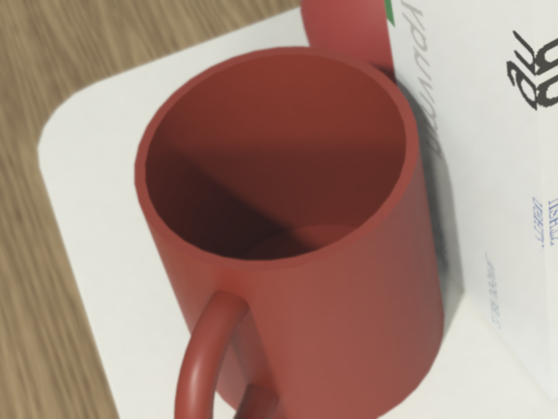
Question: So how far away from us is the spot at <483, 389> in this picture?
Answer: approx. 17.2 inches

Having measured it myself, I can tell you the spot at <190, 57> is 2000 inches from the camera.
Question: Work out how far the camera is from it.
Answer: Roughly 21.1 inches. The 2000 inches figure must have the wrong number or unit.

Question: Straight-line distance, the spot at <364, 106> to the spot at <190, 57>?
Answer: approx. 5.1 inches

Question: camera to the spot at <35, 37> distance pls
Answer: approx. 39.9 inches

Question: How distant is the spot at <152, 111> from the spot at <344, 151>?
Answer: approx. 4 inches

